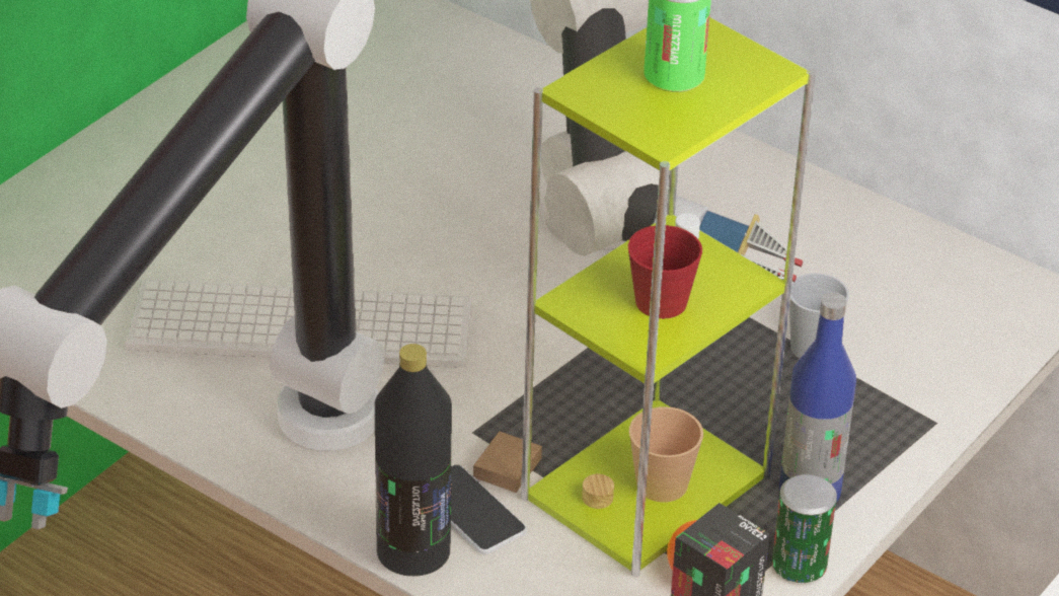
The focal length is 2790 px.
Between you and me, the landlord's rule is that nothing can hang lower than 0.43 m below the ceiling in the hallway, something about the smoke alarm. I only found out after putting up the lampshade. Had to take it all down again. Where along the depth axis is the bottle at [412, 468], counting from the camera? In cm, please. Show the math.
Real span ≈ 8.7 cm
Edge pixels: (375, 460), (451, 460)
Apparent span = 451 − 375 = 76 px
Depth = focal length × real span / apparent span = 2790 × 8.7 / 76 = 319.4 cm
